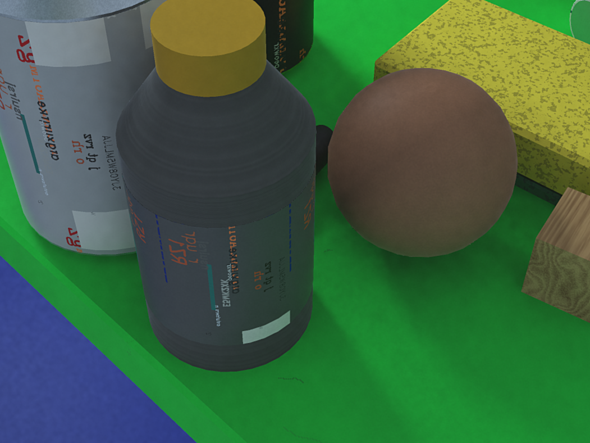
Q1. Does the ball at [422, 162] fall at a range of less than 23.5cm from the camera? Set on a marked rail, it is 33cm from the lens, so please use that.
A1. no

